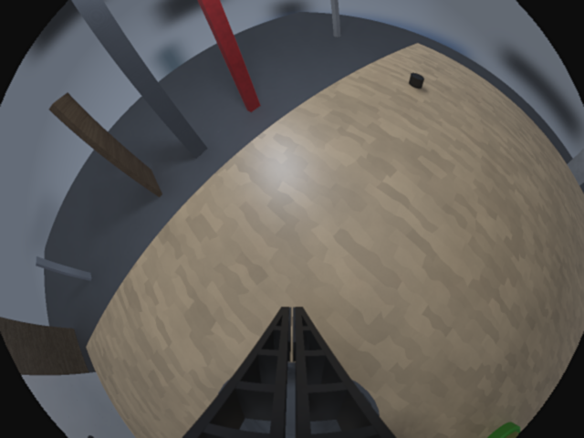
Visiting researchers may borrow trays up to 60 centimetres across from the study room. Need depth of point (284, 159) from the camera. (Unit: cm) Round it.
18 centimetres.
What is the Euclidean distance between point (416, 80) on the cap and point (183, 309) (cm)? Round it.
39 centimetres.
